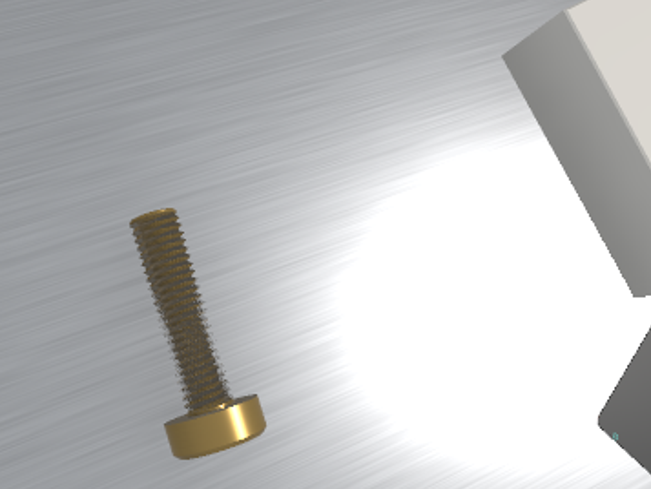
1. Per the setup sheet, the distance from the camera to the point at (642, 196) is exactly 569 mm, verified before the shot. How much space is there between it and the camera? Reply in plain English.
Using the given value, 569 mm.
